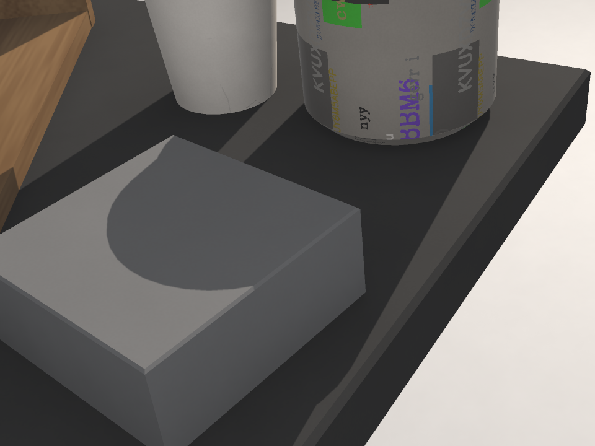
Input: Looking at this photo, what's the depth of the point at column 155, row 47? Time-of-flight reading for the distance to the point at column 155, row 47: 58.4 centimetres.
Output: 58.4 centimetres
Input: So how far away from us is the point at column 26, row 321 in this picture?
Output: roughly 31.9 centimetres
